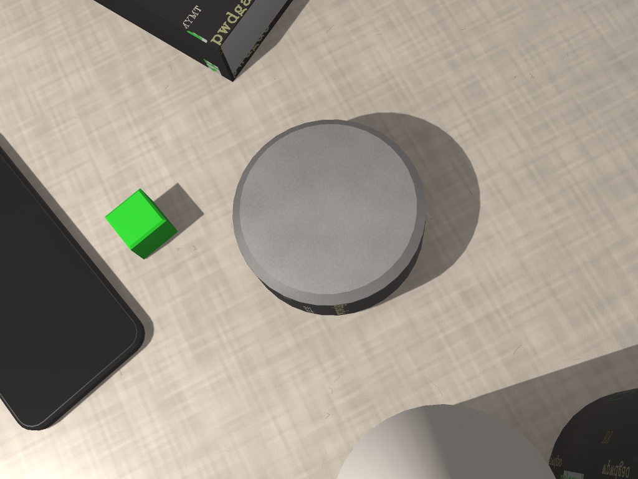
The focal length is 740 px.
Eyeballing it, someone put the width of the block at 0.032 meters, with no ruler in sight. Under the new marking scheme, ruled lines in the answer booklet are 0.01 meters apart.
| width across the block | 0.022 meters |
